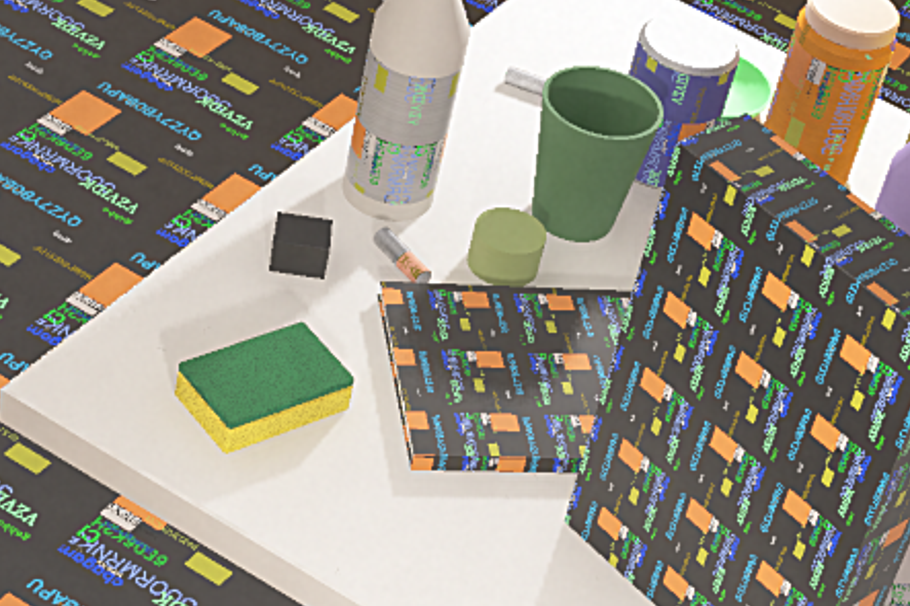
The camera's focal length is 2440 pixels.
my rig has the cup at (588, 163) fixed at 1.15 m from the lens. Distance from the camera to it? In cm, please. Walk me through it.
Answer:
Distance from the camera ≈ 115.0 cm, as given
There's nothing to calculate: the depth is 115.0 cm.
